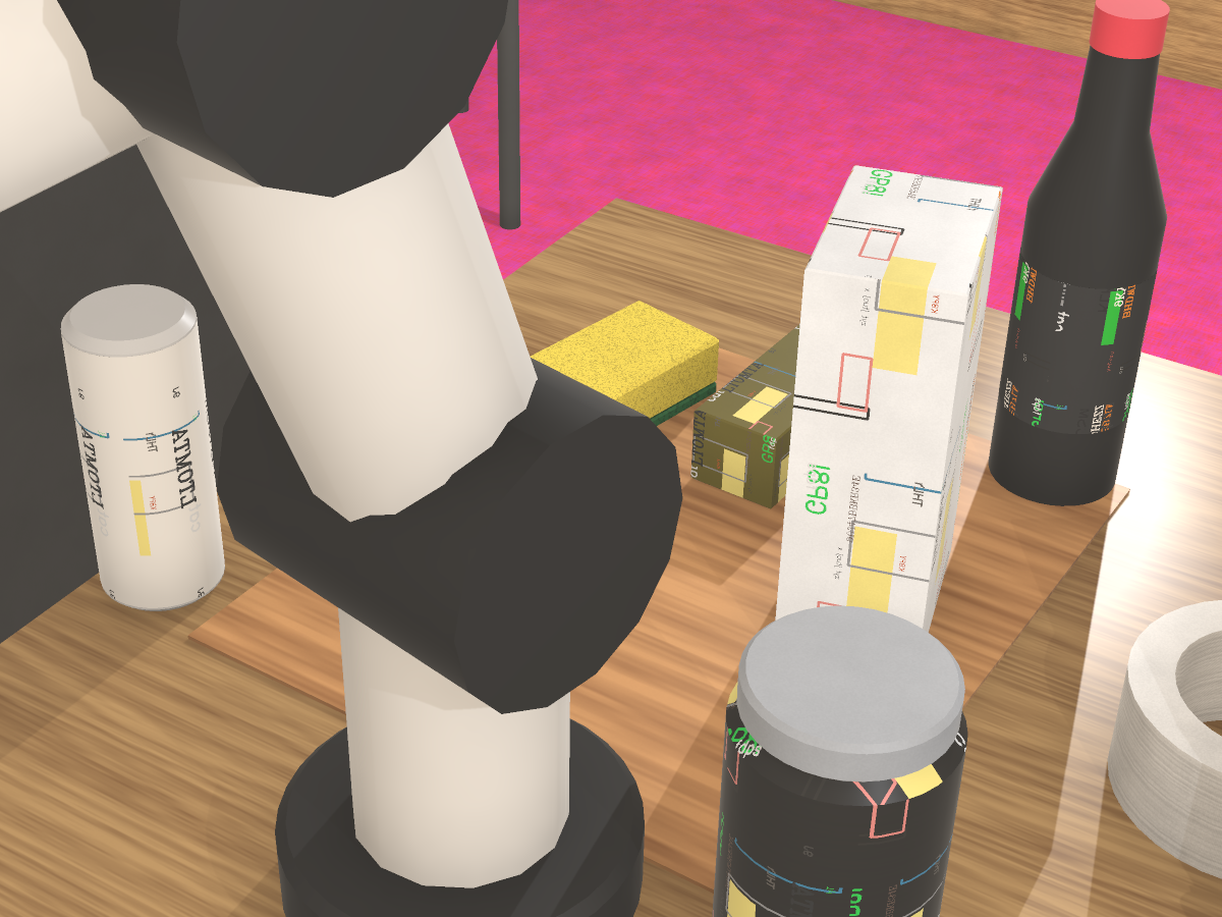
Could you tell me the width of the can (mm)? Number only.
51
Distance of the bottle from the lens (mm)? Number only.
851
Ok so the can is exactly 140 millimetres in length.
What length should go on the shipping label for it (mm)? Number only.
140
